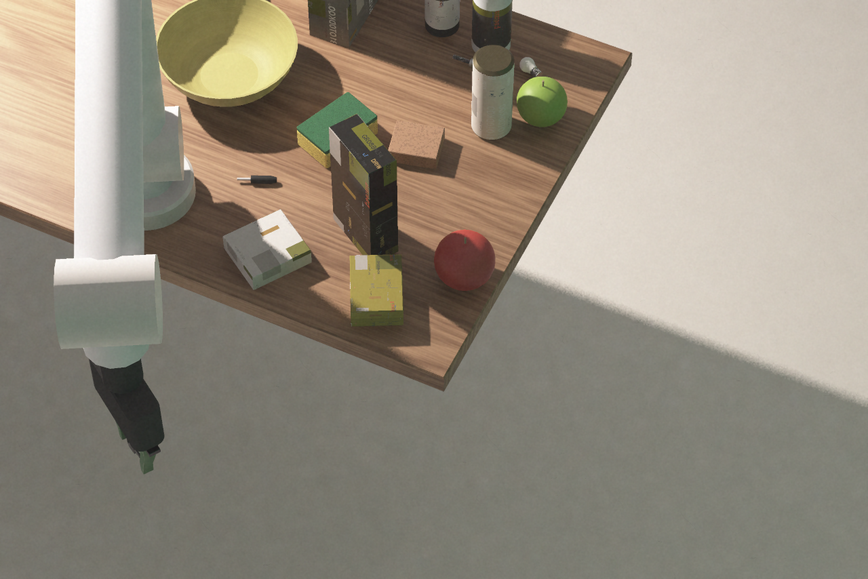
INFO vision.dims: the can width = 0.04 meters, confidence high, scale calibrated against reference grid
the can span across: 0.04 meters.
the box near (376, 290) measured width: 0.05 meters.
